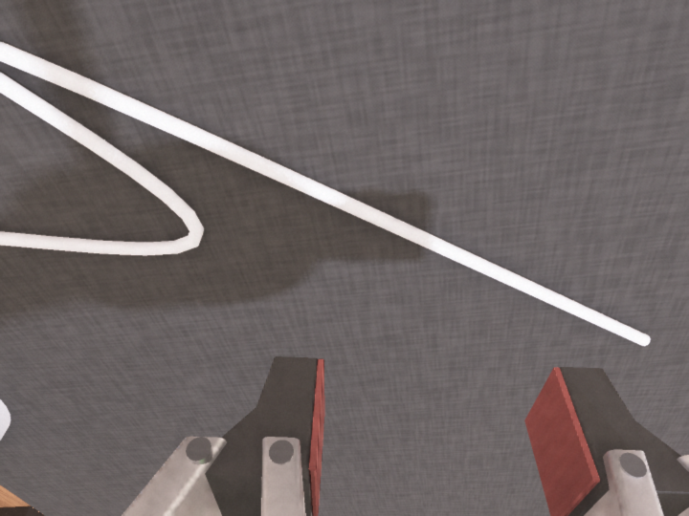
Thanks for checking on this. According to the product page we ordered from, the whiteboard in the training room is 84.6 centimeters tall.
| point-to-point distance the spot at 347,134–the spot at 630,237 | 11.4 centimeters |
